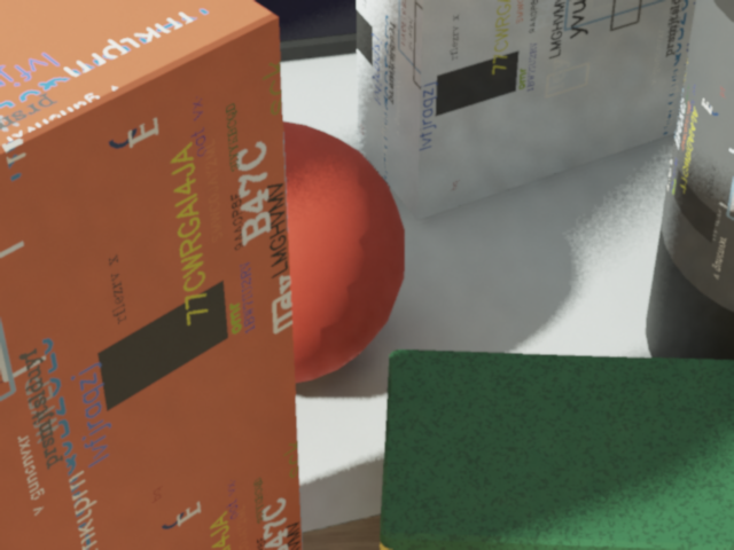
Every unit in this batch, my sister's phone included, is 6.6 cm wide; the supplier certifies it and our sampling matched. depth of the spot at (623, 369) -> The camera sees the spot at (623, 369) at a depth of 40.9 cm.
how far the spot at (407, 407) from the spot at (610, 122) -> The vector from the spot at (407, 407) to the spot at (610, 122) has a length of 16 cm.
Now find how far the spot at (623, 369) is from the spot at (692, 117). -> A straight line from the spot at (692, 117) to the spot at (623, 369) would be 6.5 cm long.
